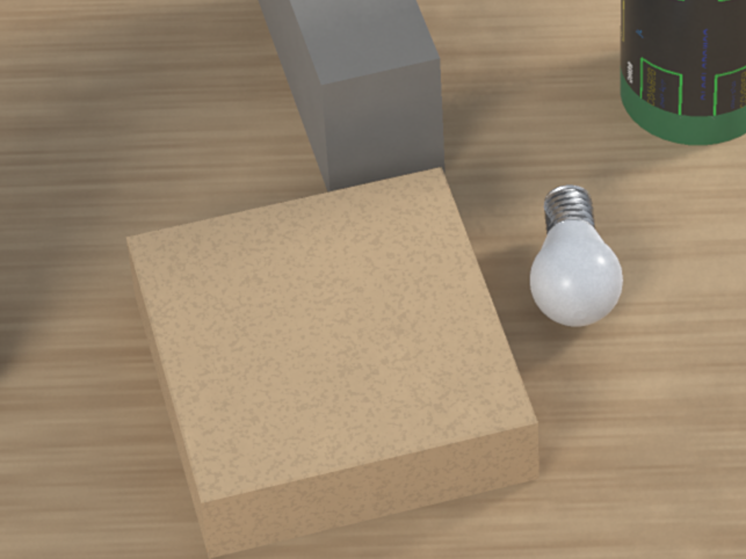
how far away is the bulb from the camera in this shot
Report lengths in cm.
109.7 centimetres

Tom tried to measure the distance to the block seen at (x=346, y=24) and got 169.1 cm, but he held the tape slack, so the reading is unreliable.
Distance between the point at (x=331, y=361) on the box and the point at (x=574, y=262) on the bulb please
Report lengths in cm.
8.9 centimetres

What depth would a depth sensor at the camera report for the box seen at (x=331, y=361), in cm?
106.8 centimetres

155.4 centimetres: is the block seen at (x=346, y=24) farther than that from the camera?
No

